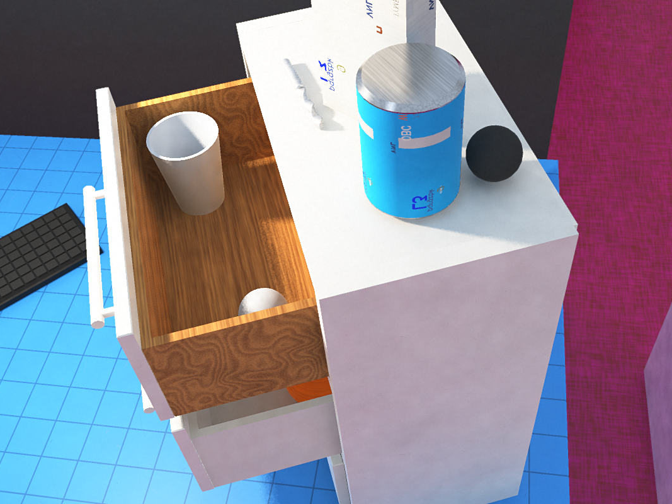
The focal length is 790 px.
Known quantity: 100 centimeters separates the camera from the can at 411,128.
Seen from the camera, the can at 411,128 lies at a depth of 100 centimeters.
